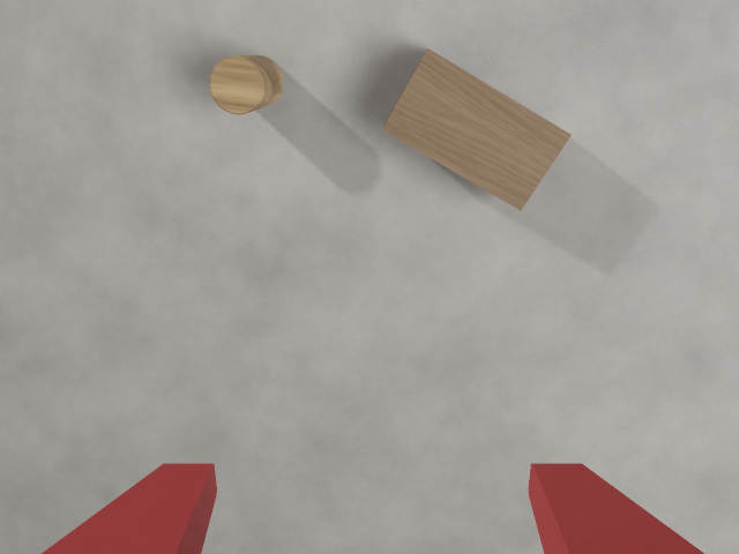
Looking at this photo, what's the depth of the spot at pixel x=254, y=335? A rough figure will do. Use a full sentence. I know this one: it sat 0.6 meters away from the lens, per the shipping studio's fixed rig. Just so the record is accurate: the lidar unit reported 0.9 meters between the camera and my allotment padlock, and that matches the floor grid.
The scene depth at the spot at pixel x=254, y=335 is 0.6 meters.
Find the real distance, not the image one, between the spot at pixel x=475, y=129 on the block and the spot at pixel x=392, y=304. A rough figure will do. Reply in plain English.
Straight-line distance, the spot at pixel x=475, y=129 on the block to the spot at pixel x=392, y=304: 0.18 meters.
